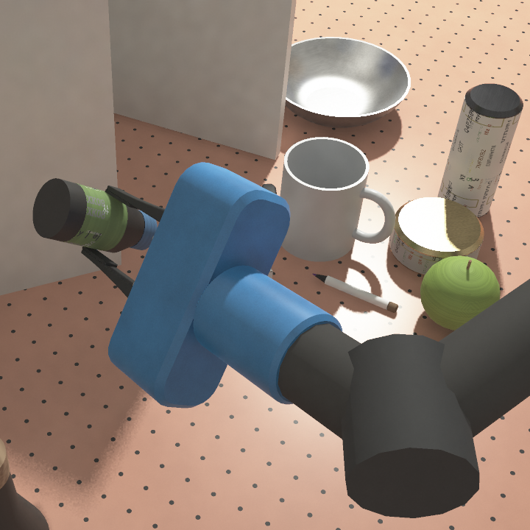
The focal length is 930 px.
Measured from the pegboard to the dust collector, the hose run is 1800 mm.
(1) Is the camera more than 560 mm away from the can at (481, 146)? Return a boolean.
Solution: True
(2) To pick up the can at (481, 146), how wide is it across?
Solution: 53 mm.
